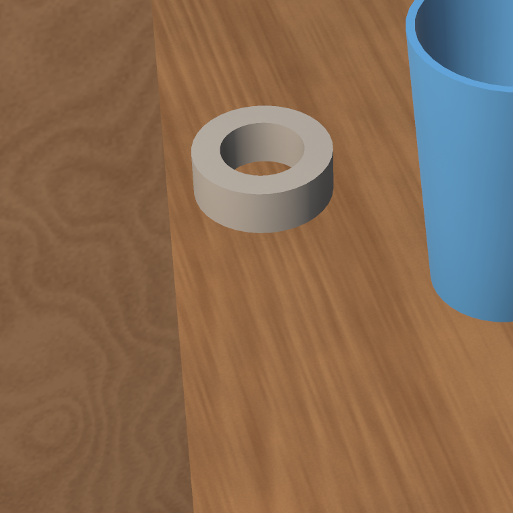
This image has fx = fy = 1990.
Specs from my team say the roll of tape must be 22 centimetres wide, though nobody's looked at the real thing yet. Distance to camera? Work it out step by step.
Actual span ≈ 5.2 cm
Edge pixels: (192, 169), (332, 169)
Apparent span = 332 − 192 = 140 px
Depth = focal length × actual span / apparent span = 1990 × 5.2 / 140 = 73.9 cm
